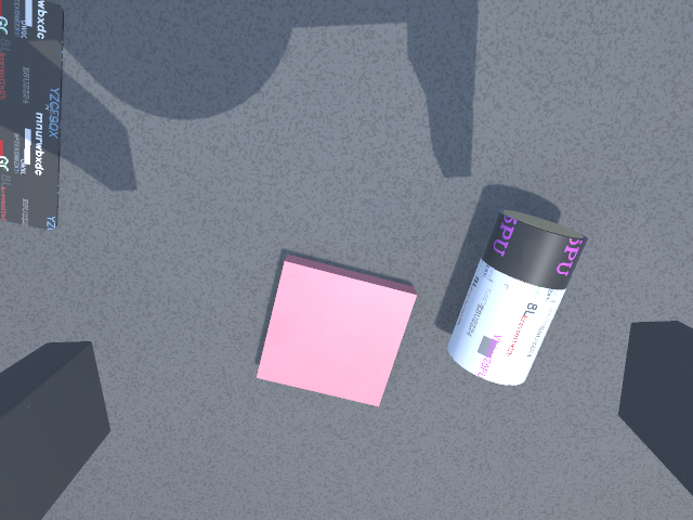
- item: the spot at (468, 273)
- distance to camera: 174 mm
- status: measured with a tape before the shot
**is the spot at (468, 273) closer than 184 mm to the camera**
yes

